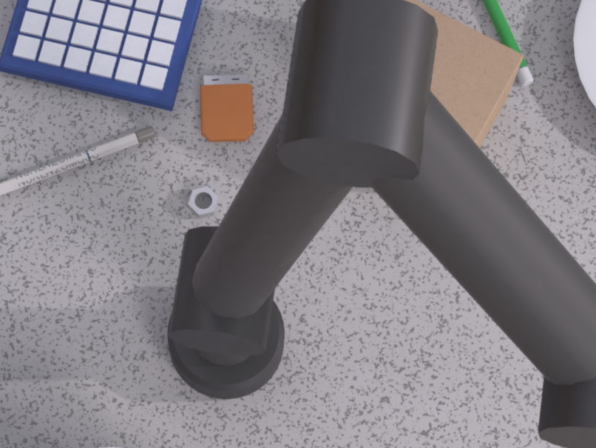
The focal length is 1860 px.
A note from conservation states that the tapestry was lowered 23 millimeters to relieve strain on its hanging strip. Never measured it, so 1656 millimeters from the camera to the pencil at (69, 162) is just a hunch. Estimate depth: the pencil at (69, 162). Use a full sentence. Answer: Relative to the camera, the pencil at (69, 162) sits at a depth of 1324 millimeters.
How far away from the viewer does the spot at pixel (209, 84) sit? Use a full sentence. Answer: The z-distance from the camera to the spot at pixel (209, 84) is 1345 millimeters.
